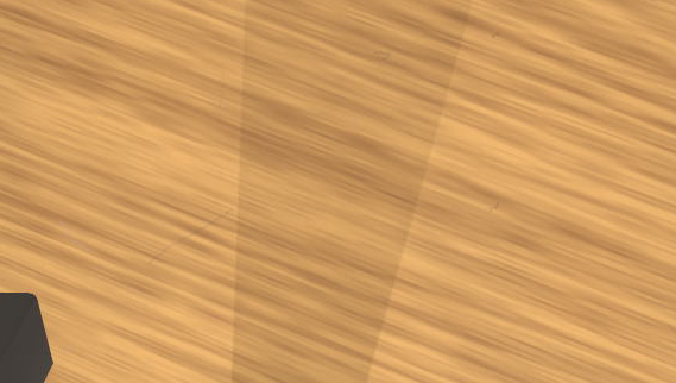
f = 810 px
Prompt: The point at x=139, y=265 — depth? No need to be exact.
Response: ~35 cm

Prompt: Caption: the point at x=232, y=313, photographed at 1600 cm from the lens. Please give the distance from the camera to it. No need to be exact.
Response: Roughly 34 cm. The 1600 cm figure must have the wrong number or unit.

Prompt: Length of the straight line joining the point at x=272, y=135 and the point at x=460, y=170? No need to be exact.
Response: ~8 cm

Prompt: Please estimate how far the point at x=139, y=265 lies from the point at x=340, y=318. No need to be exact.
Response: ~9 cm

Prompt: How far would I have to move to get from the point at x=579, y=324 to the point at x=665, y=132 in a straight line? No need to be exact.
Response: ~8 cm

